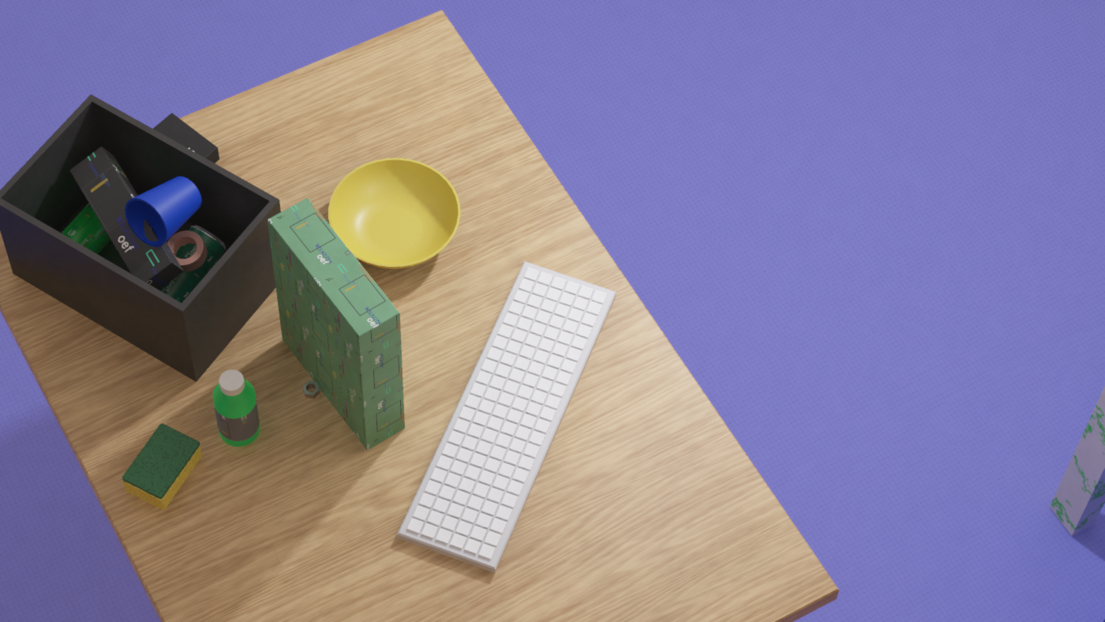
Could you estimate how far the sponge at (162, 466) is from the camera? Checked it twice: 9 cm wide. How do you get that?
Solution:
Real size ~ 9.0 cm (given)
Edges: (140, 451), (183, 481)
Size in pixels = sqrt((183 - 140)**2 + (481 - 451)**2) = 52 px
Focal length ~ 2350 px
Depth = focal length * real size / size in pixels = 2350 * 9.0 / 52 = 406.7 cm
